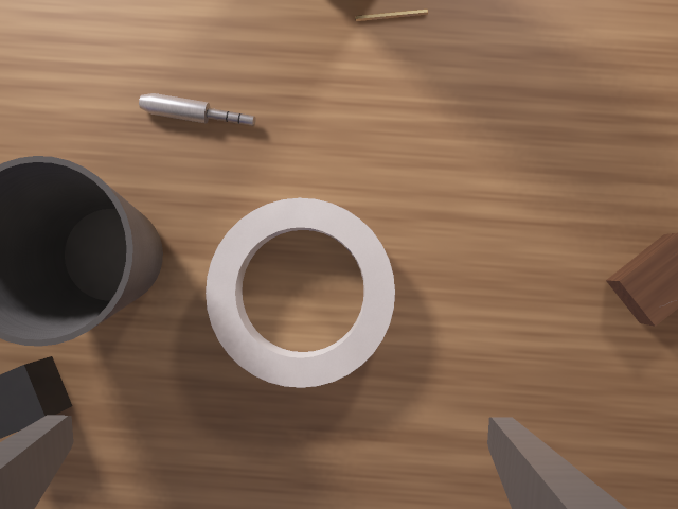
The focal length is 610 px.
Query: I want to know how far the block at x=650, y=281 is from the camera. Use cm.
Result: Somewhere near 36 cm.
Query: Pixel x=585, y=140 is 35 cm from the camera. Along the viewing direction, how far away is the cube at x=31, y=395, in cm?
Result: Depth: 31.8 cm.
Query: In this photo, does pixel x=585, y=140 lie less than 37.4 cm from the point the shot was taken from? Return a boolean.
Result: True
